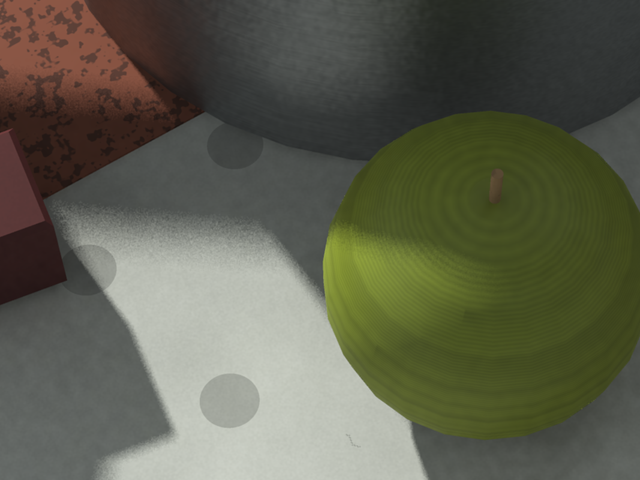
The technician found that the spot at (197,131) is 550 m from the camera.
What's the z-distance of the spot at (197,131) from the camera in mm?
That 550 m doesn't fit this picture. I'd estimate 550 millimetres.
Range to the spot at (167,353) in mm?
520 millimetres
